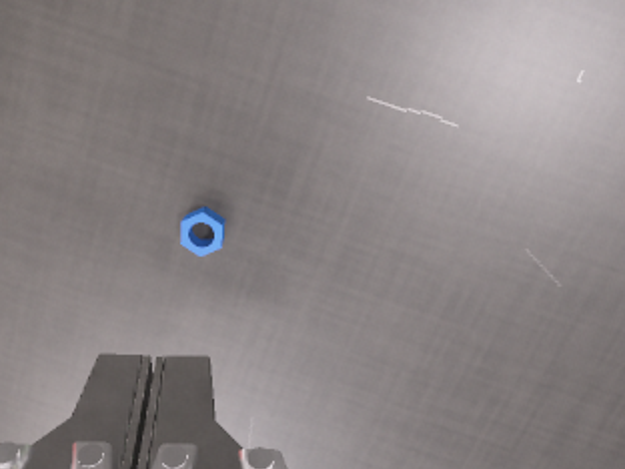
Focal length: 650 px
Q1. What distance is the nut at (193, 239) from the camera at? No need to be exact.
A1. Around 0.2 meters.

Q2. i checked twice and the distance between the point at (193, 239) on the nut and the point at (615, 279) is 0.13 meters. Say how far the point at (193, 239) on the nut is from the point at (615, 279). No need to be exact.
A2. 0.13 meters.

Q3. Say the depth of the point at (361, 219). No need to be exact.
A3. Around 0.2 meters.

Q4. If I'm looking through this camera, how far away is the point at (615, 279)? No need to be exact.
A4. Around 0.21 meters.

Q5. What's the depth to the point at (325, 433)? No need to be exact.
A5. Around 0.23 meters.

